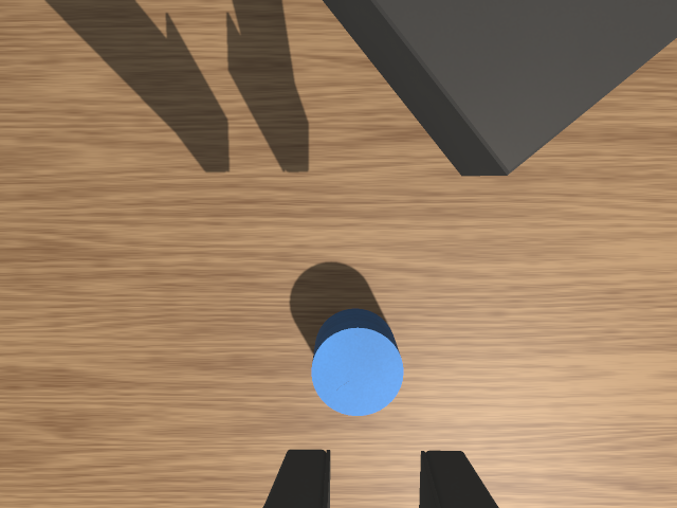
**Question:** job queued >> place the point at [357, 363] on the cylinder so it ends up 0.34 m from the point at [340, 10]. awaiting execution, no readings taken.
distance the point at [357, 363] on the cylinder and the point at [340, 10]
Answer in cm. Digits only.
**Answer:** 11.5

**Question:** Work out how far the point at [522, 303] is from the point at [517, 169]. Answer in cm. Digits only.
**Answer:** 5

